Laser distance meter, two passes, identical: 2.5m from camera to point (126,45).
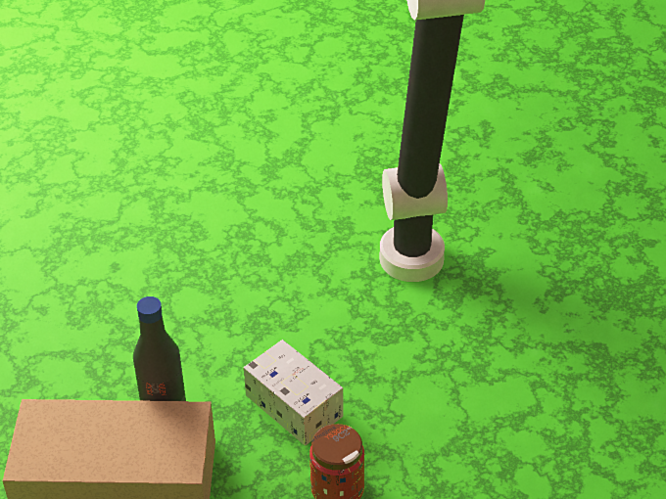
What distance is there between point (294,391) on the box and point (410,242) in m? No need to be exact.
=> 0.3m.
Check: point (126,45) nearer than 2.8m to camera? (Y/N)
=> Y.
